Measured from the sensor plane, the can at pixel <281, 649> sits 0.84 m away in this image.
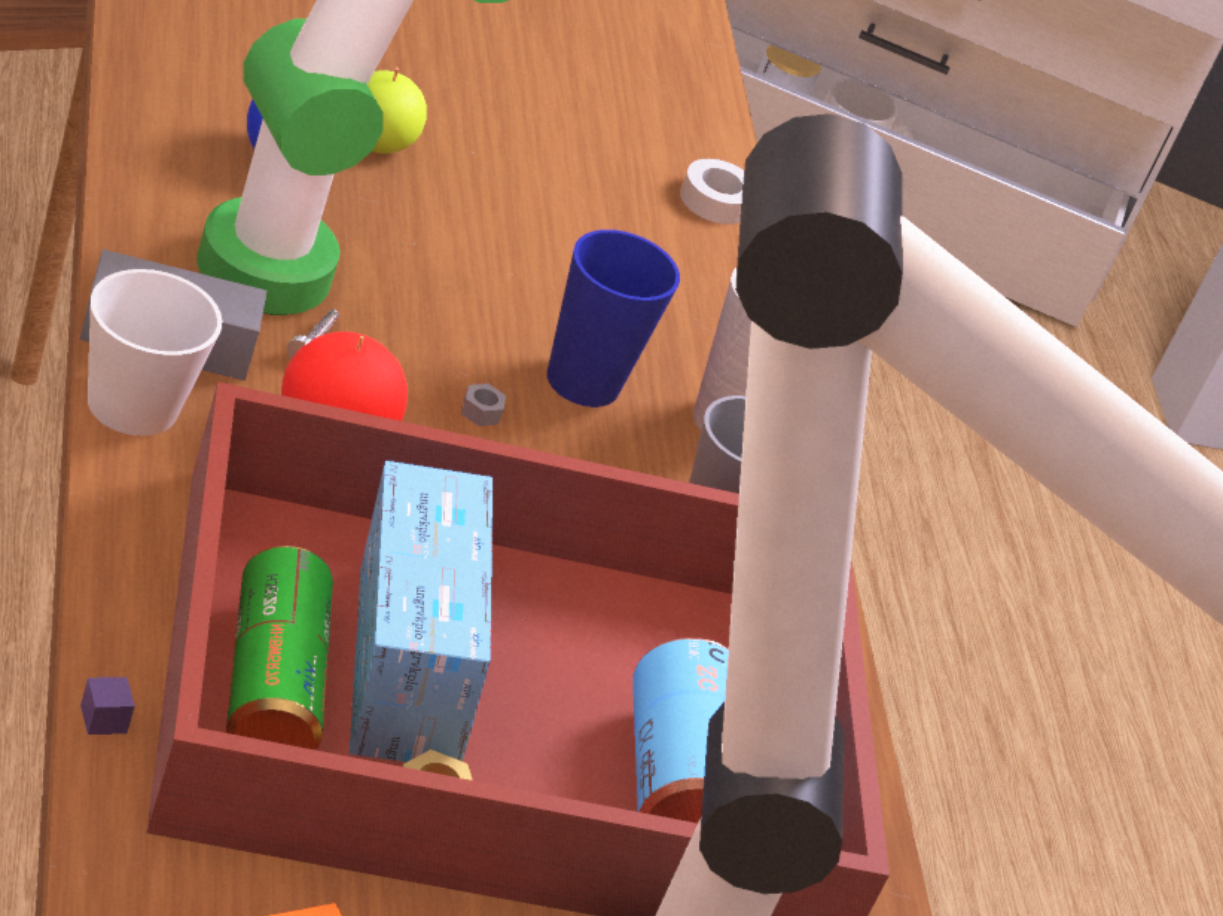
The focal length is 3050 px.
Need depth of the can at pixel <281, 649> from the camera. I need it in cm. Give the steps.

Distance: about 84.0 cm (from the question)
There's nothing to calculate: the depth is 84.0 cm.
